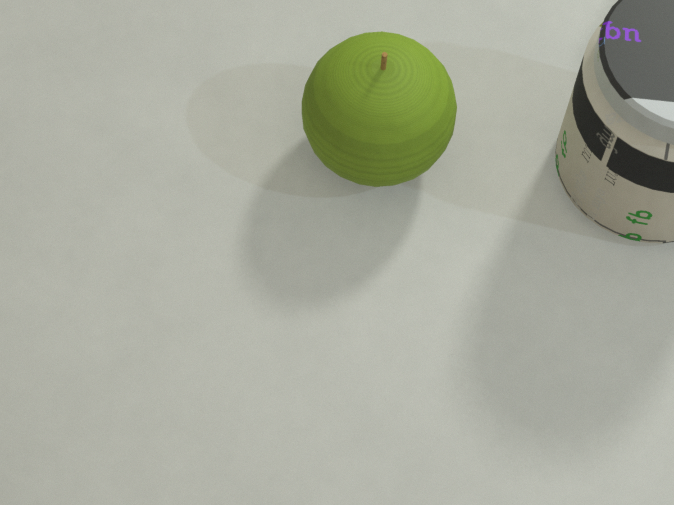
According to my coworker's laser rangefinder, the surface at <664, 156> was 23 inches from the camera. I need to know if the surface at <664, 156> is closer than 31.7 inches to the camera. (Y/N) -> Y
